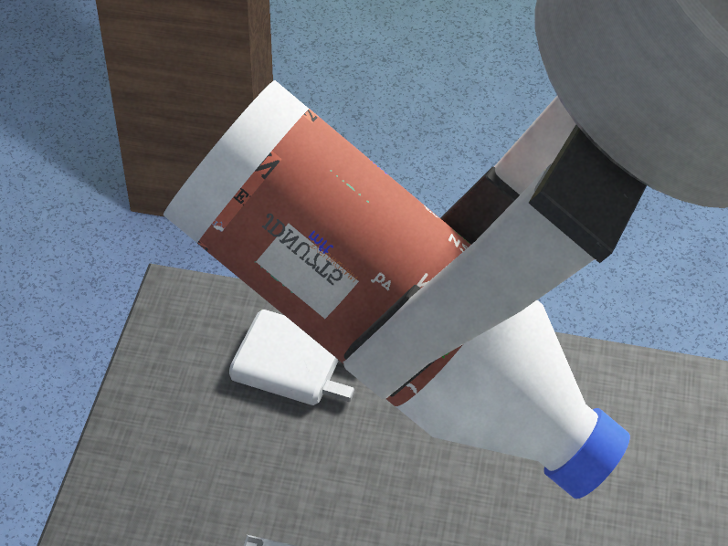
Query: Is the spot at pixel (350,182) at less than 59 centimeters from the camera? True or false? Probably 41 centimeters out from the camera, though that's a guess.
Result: true
